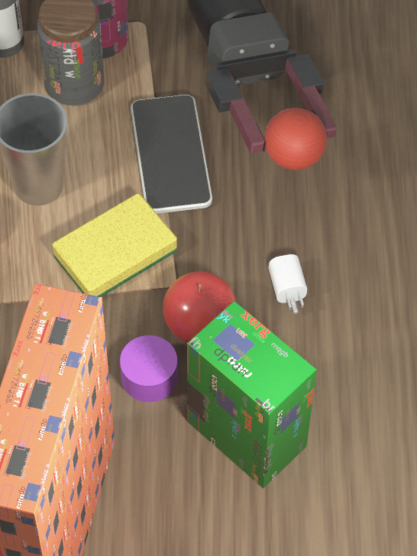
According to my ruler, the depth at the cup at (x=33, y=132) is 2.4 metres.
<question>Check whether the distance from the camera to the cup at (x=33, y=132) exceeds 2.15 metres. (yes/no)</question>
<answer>yes</answer>
